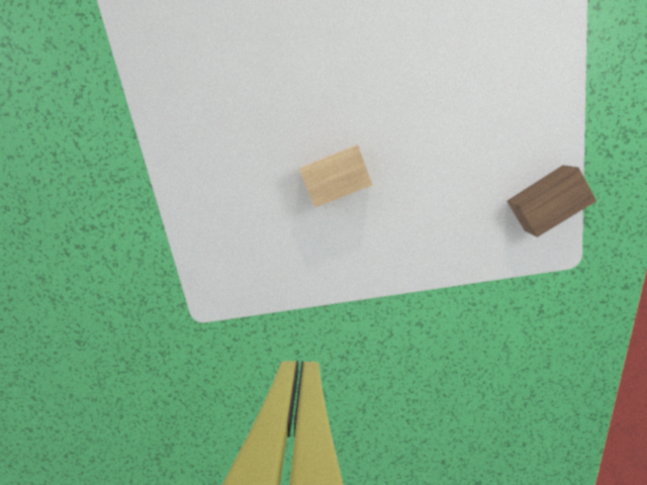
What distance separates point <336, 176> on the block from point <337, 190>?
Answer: 13 millimetres
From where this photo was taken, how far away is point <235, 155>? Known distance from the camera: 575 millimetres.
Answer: 575 millimetres
